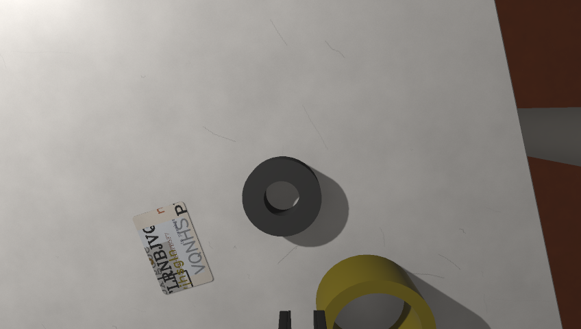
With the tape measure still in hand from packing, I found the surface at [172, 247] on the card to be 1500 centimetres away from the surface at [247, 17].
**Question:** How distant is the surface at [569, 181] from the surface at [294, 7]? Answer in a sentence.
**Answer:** They're about 133.4 centimetres apart.

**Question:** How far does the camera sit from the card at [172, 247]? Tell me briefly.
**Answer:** Depth: 31.4 centimetres.

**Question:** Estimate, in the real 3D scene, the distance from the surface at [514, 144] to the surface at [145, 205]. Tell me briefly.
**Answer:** Somewhere around 34.8 centimetres.

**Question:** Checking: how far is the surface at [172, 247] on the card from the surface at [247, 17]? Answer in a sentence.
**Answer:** About 22.7 centimetres, going by the photo. Is 1500 centimetres a typo?

